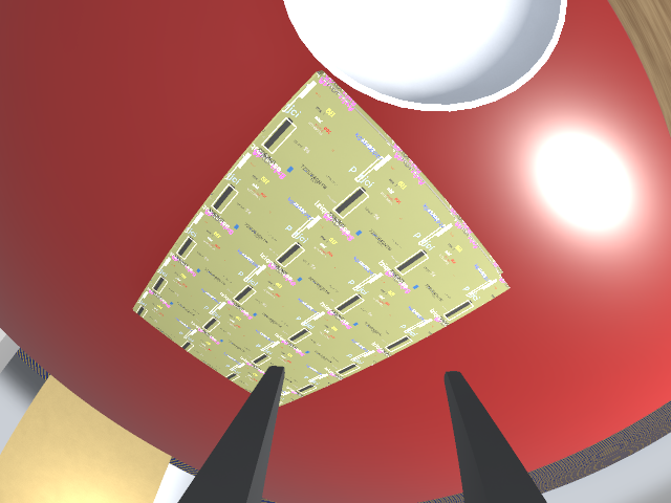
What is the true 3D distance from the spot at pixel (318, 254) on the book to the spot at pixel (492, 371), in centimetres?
Around 19.8 cm.

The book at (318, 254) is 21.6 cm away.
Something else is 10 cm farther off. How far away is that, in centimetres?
31.6 cm.

